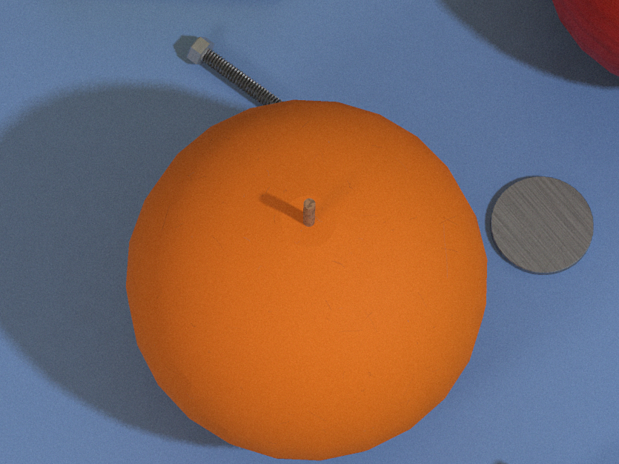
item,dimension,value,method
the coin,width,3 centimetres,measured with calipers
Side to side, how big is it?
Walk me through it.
Real size = 3.0 cm (given)
No estimate is needed, so the answer is 3.0 cm.
